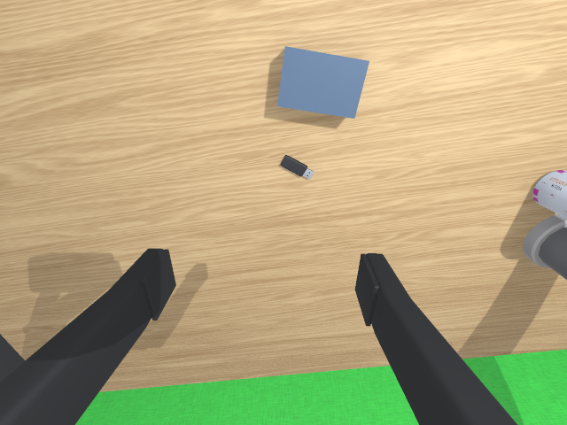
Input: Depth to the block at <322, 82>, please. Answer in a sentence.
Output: The z-distance from the camera to the block at <322, 82> is 11.7 inches.
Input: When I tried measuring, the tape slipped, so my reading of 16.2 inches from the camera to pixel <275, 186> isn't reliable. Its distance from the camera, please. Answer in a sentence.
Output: Pixel <275, 186> is at a depth of 15.3 inches.
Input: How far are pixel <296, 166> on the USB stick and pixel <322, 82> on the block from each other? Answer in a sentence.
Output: Going straight from pixel <296, 166> on the USB stick to pixel <322, 82> on the block covers 4.3 inches.
